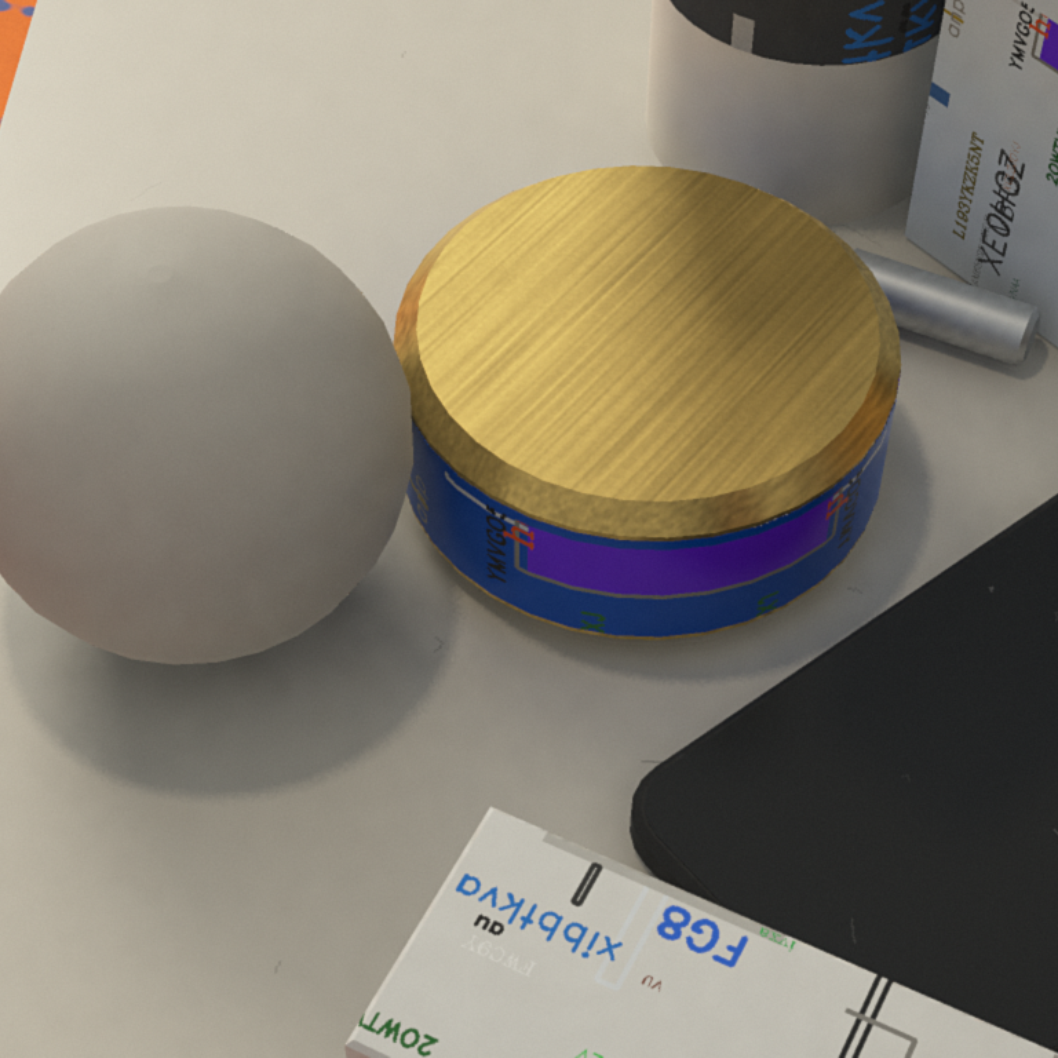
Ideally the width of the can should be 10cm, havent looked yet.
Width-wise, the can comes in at 8cm.
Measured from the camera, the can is 38.3cm away.
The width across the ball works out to 6.9cm.
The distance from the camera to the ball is 33.9cm.
